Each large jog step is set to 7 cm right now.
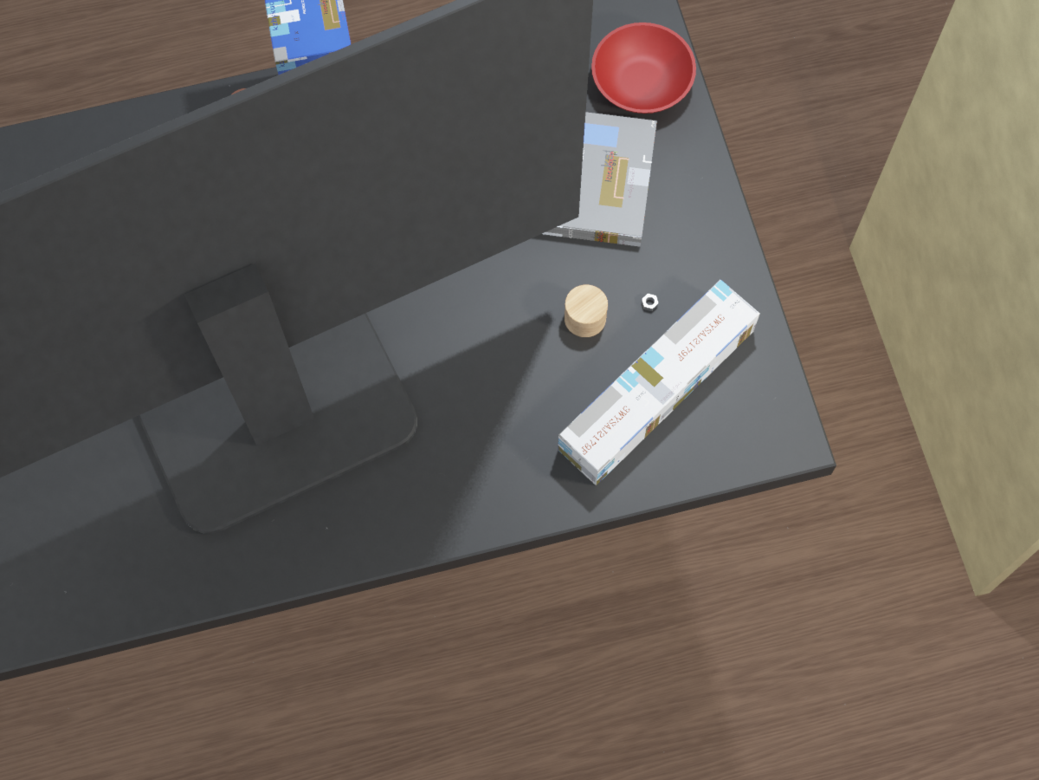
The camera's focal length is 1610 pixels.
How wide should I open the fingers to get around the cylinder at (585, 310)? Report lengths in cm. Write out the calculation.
Depth ~ 142.0 cm
Endpoints: (564, 311), (606, 311)
Size in the image = 606 - 564 = 42 px
True size = depth * size in the image / focal length = 142.0 * 42 / 1610 = 3.7 cm
